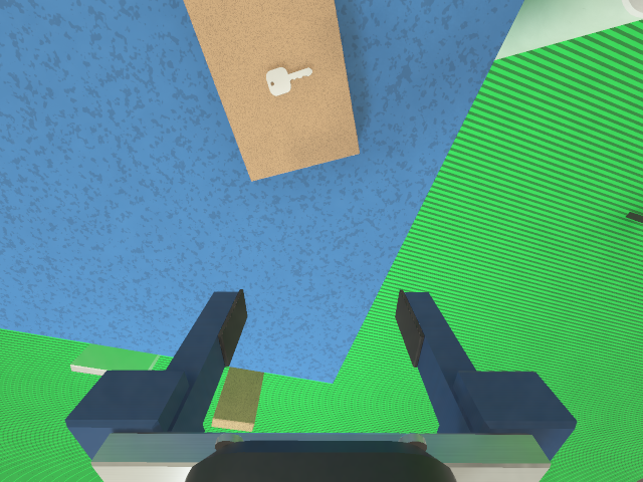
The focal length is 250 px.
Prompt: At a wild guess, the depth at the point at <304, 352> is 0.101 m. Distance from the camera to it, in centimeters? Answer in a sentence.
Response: That's 54.6 centimeters.

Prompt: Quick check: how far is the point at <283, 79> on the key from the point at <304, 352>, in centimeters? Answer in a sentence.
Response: I get 49.6 centimeters.

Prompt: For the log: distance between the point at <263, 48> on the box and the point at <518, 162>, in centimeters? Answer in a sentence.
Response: They're about 134.5 centimeters apart.

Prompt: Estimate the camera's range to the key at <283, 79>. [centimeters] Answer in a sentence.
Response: The depth is 28.6 centimeters.

